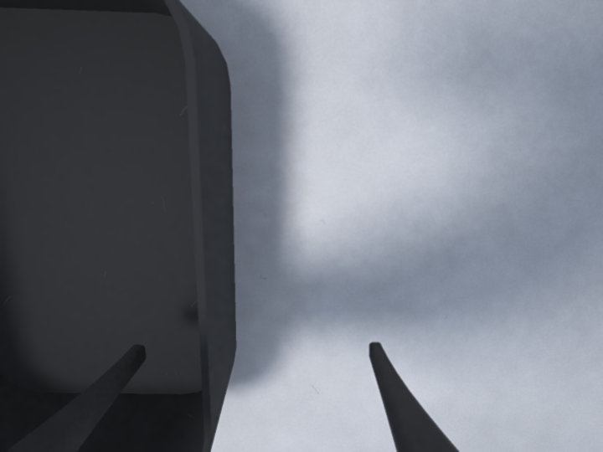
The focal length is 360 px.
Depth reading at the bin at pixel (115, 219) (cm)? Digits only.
14.5
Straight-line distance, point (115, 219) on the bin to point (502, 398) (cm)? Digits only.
19.5
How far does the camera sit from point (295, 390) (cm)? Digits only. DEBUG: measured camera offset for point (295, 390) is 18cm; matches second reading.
18
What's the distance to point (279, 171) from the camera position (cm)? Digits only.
15.2
